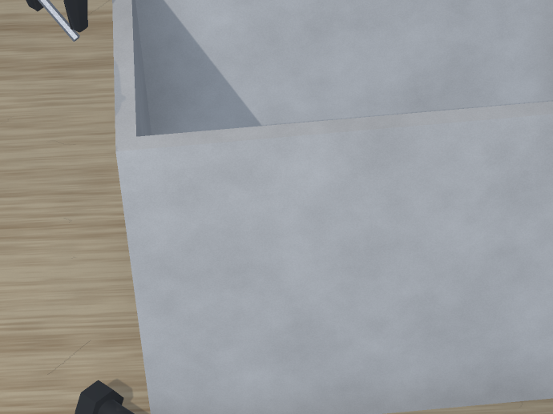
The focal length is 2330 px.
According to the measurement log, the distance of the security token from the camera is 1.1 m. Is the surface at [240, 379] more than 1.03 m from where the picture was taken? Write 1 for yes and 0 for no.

1

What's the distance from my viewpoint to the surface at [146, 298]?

Roughly 1.34 m.

